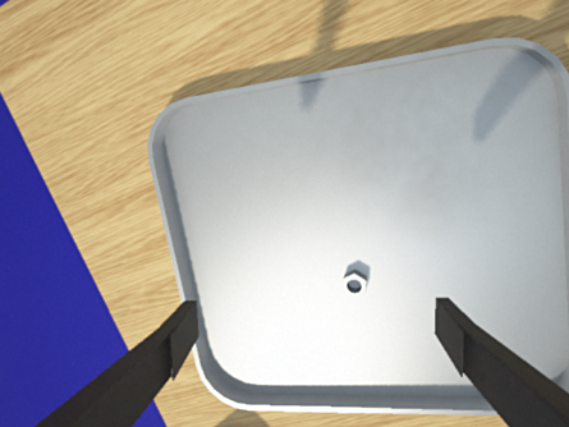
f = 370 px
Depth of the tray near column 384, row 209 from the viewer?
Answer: The tray near column 384, row 209 sits about 24.6 centimetres away.
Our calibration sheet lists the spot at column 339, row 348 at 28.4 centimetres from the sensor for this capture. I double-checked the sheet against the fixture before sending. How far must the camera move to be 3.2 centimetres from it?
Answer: Going by the figure you gave, it's 25.2 centimetres.
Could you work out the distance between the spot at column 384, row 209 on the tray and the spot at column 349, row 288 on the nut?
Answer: I get 6.2 centimetres.
